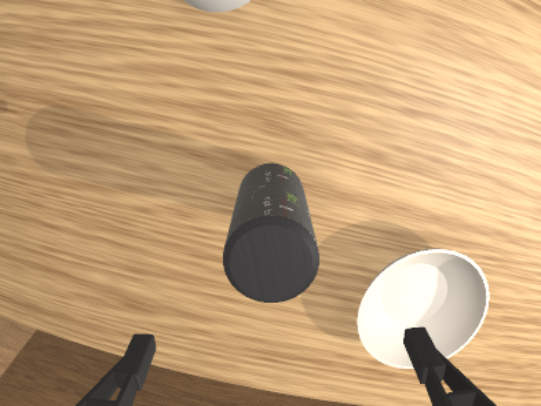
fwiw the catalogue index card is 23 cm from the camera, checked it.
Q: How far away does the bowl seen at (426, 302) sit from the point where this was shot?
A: The bowl seen at (426, 302) sits 39.2 cm from the camera.
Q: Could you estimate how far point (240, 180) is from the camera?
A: In camera coordinates, point (240, 180) has a depth of 36.1 cm.
